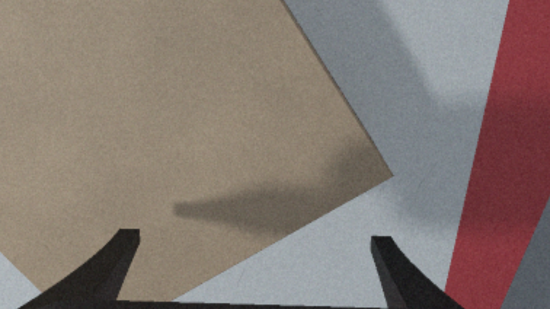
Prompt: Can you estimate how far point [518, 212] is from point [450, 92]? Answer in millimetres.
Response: 78 mm

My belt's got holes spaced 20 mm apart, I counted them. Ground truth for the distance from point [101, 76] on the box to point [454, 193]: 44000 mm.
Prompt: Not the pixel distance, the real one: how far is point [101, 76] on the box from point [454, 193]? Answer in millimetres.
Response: That 44000 mm doesn't fit this picture. I'd estimate 176 mm.

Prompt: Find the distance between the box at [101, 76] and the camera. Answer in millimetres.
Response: 150 mm

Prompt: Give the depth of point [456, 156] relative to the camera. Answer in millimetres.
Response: 213 mm

